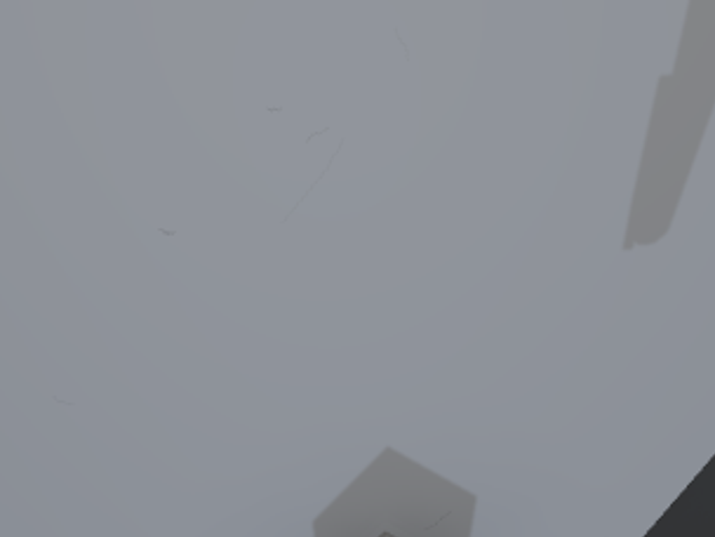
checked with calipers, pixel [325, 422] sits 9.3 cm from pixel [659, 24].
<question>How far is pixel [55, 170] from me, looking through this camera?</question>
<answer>12.8 cm</answer>
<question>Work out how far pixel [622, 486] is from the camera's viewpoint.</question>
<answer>17.6 cm</answer>
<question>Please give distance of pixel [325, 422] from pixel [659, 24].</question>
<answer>9.3 cm</answer>
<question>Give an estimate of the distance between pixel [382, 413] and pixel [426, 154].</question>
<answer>5.5 cm</answer>
